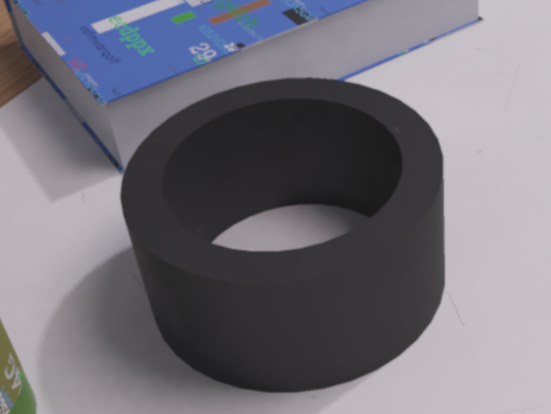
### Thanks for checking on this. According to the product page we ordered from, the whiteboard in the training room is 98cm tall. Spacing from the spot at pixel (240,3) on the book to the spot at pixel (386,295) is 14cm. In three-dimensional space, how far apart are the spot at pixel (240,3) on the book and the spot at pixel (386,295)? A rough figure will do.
14cm

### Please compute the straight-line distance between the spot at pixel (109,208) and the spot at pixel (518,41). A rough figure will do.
15cm

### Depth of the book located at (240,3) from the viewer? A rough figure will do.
33cm

